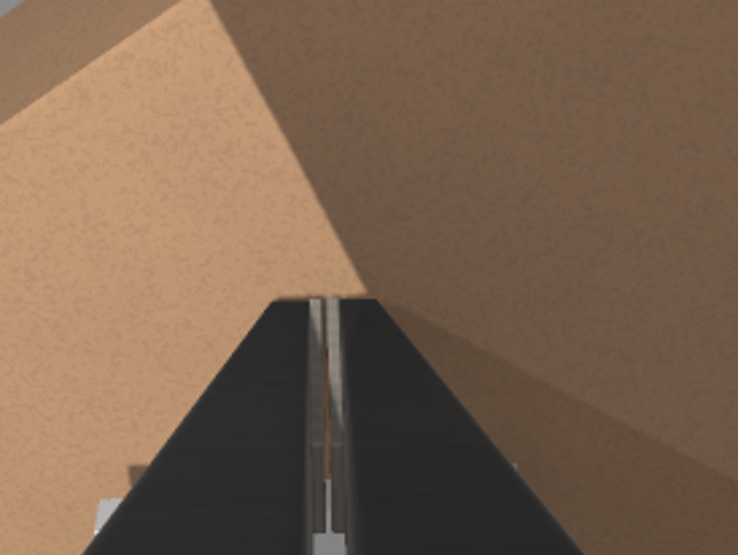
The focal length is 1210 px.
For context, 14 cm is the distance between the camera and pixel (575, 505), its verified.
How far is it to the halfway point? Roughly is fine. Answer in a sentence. That would be 7 cm.
